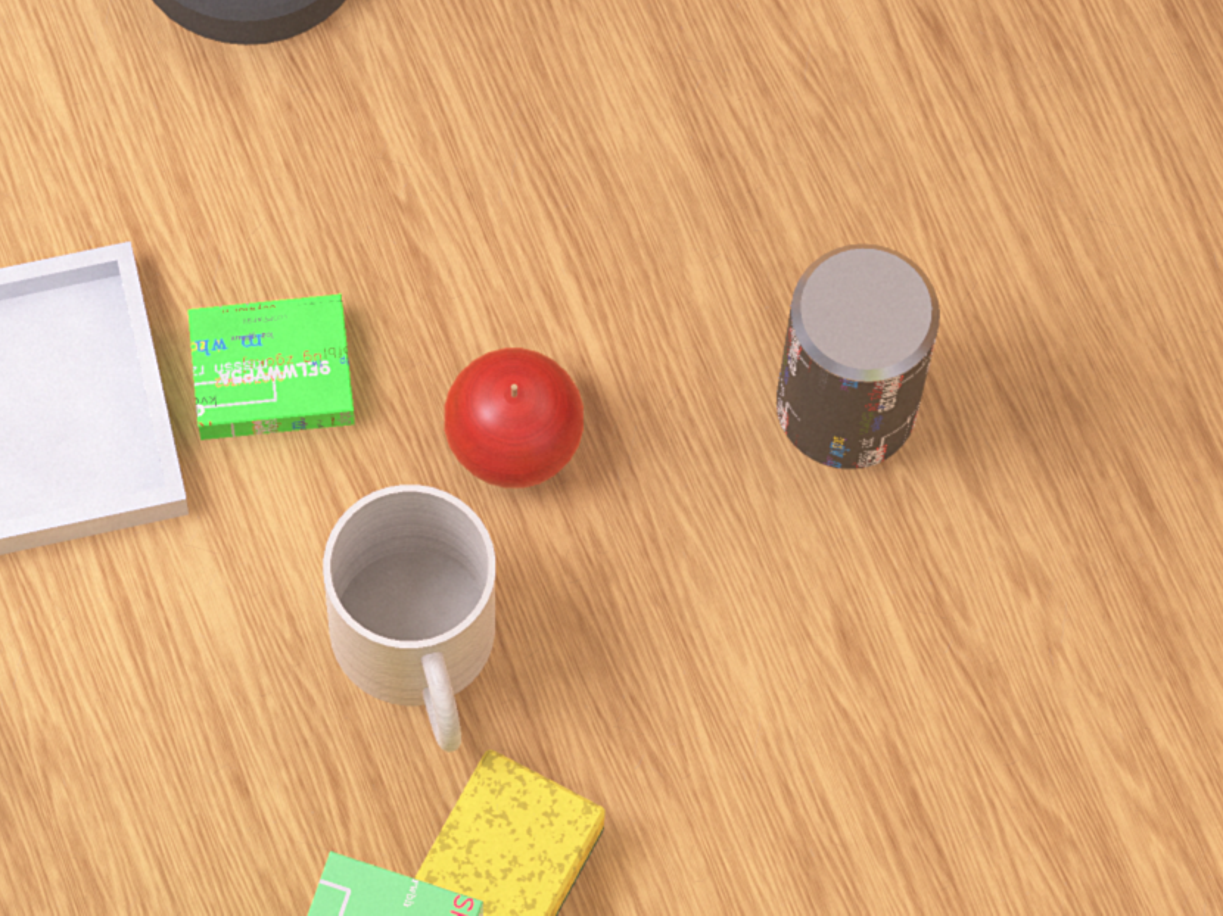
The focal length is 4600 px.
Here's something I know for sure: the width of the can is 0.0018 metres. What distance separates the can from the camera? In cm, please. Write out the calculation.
0.0018 metres can't be right, so I'll go by the picture.
True size ≈ 6.4 cm
Edges: (786, 339), (927, 373)
Size in the image = √((927 − 786)² + (373 − 339)²) = 145 px
Depth = focal length × true size / size in the image = 4600 × 6.4 / 145 = 203.0 cm
